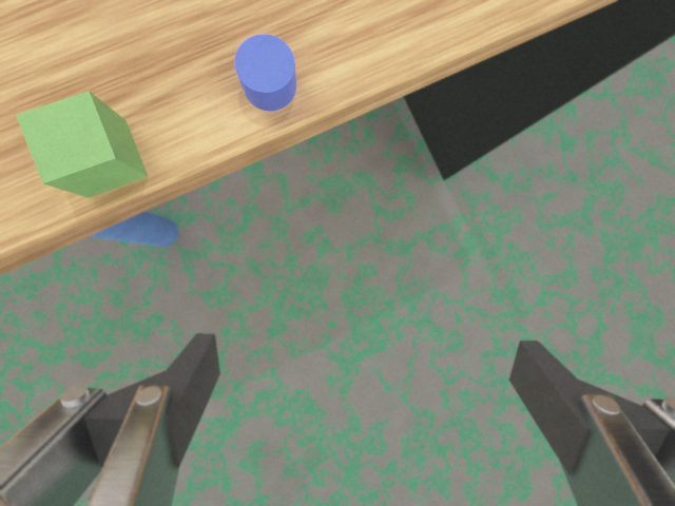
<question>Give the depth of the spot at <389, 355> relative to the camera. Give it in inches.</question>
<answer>Approximately 45 inches.</answer>
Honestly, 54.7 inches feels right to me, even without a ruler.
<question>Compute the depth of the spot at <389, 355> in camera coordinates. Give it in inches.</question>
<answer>About 45 inches from the camera.</answer>
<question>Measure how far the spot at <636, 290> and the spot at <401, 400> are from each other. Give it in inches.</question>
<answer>35.2 inches or so.</answer>
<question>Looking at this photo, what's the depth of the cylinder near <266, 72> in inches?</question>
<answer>Looks like 7 inches.</answer>
